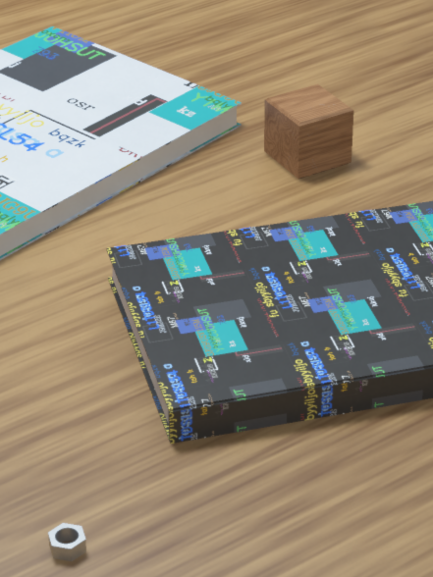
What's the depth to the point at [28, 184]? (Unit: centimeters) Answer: 81.9 centimetres
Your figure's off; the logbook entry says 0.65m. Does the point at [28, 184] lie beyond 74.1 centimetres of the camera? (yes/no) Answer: no
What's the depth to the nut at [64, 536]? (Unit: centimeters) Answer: 49.6 centimetres
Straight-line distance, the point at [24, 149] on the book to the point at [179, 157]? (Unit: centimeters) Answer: 6.5 centimetres
